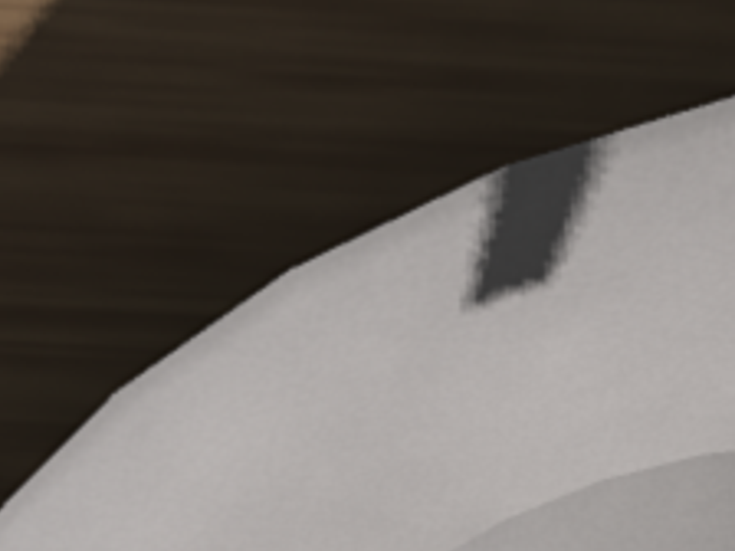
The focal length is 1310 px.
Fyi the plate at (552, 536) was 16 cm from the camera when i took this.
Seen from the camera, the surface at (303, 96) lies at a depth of 13.9 cm.
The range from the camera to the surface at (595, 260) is 12.8 cm.
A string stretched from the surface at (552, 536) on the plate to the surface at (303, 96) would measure 6.1 cm.
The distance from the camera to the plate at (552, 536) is 16 cm.
